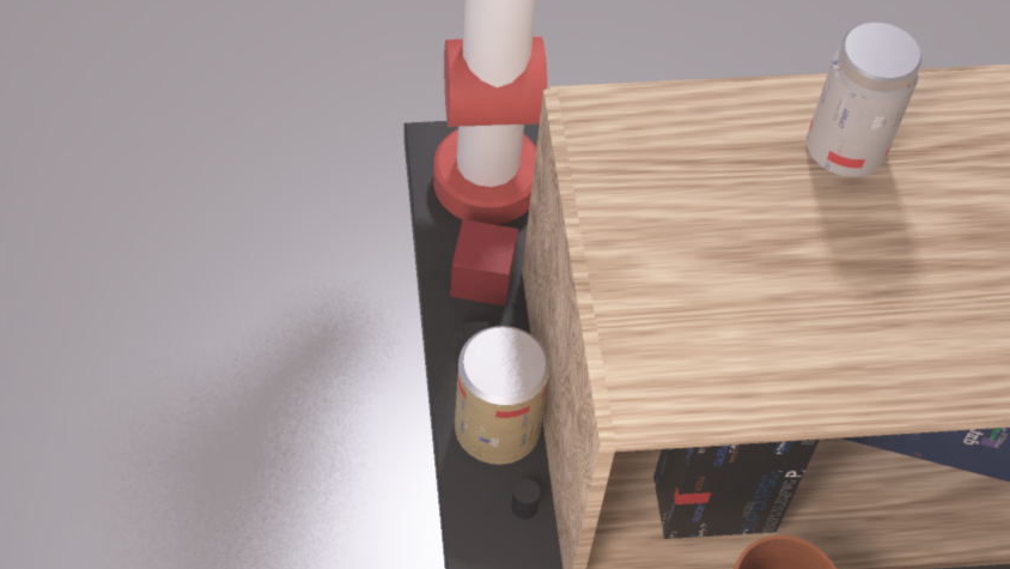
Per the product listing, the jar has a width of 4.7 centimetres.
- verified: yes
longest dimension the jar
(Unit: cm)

roughly 9.4 centimetres

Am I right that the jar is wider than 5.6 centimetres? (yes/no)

no

